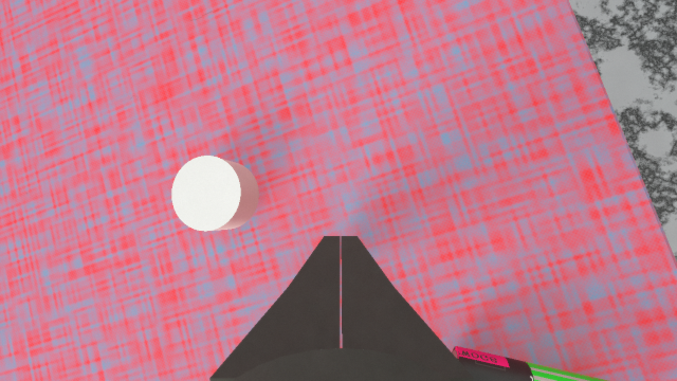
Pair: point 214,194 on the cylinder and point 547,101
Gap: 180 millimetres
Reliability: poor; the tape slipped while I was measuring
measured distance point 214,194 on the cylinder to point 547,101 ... 152 millimetres
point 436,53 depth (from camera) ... 174 millimetres
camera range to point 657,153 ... 714 millimetres
